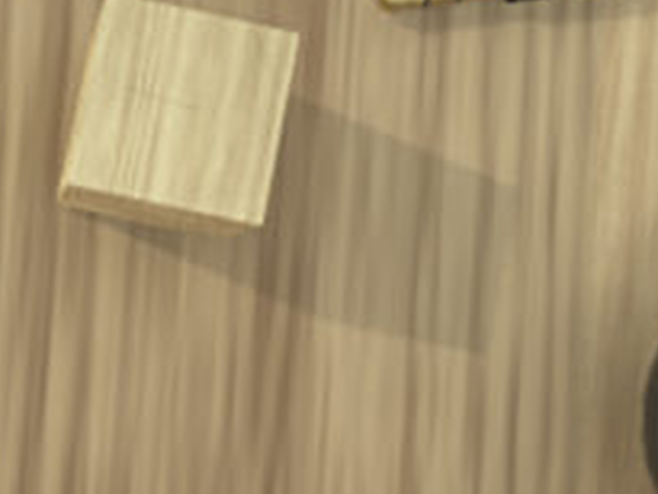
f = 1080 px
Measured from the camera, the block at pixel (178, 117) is 20.3 centimeters away.
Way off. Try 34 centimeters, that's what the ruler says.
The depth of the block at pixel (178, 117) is 34 centimeters.
